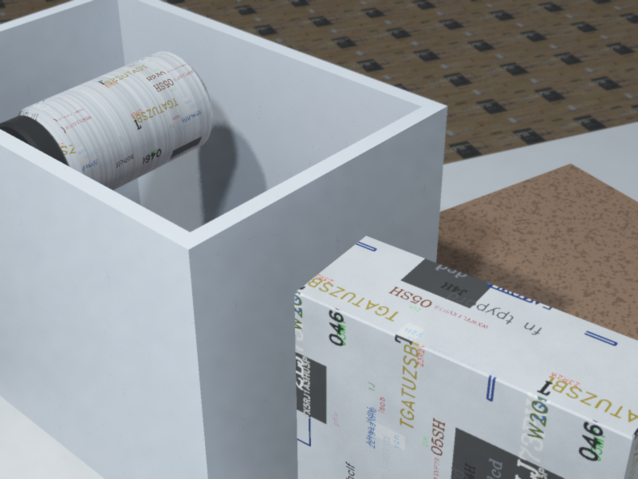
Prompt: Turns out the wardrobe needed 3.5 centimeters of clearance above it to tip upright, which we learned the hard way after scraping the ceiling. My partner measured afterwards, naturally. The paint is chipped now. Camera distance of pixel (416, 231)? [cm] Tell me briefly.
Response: 63.4 centimeters or so.

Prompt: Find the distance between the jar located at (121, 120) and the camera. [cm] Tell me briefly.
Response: The jar located at (121, 120) sits about 62.8 centimeters away.

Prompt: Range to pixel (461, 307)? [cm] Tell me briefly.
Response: 47 centimeters or so.

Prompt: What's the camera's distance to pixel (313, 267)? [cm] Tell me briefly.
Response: About 56.6 centimeters.

